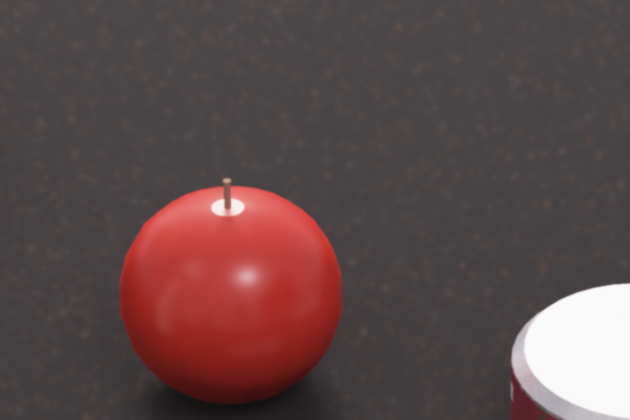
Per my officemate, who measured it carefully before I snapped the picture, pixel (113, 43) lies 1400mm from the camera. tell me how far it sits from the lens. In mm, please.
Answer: 1400
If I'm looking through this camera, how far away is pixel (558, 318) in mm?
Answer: 1123
